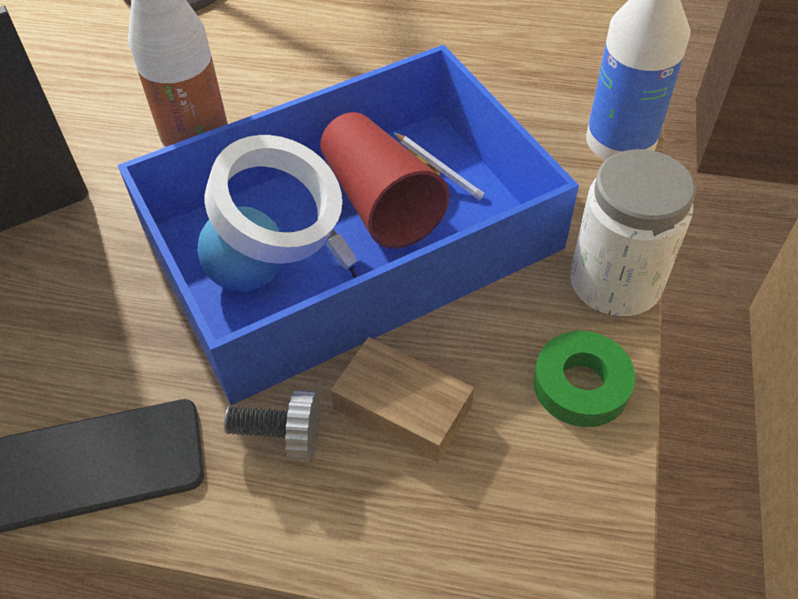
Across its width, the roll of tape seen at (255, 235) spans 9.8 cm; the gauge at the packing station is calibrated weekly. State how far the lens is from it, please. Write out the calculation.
Actual size = 9.8 cm (as stated)
Edges: (210, 173), (334, 225)
Size in pixels = √((334 - 210)² + (225 - 173)²) = 134 px
Focal length ≈ 840 px
Depth = focal length × actual size / size in pixels = 840 × 9.8 / 134 = 61.4 cm
